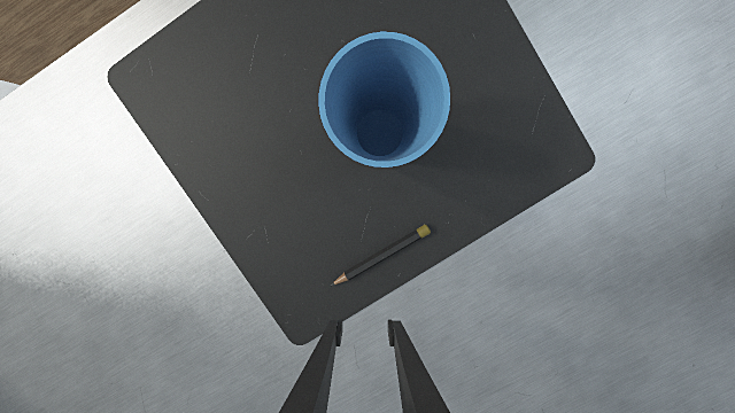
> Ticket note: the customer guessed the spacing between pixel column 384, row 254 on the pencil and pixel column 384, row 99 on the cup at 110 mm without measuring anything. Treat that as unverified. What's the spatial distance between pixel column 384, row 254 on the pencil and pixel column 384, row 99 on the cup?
130 mm.
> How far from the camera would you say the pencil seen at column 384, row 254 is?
260 mm.
